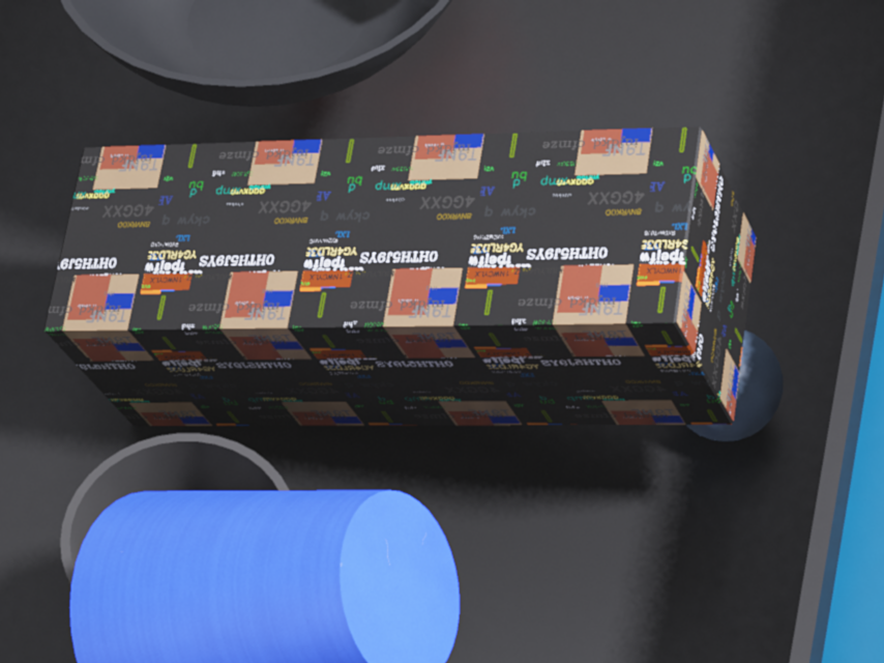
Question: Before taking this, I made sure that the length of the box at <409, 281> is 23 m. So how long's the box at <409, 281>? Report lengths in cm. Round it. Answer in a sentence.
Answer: I think there's been a mix-up: it looks like 23 centimeters, not 23 m.

